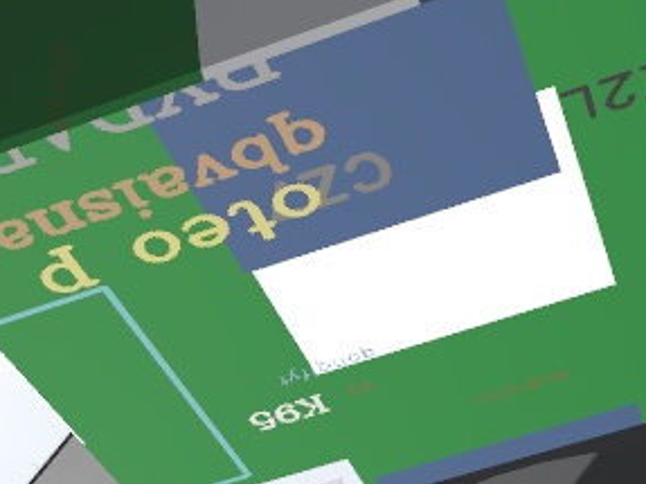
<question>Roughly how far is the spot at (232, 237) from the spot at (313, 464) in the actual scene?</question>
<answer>about 45 millimetres</answer>
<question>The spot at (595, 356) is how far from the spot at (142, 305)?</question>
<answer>about 54 millimetres</answer>
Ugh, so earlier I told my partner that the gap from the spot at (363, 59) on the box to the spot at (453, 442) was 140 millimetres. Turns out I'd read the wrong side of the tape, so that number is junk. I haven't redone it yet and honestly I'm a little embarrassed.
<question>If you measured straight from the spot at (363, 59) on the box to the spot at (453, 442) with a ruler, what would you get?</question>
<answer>about 66 millimetres</answer>
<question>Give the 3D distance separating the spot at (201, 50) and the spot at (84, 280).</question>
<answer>about 31 millimetres</answer>
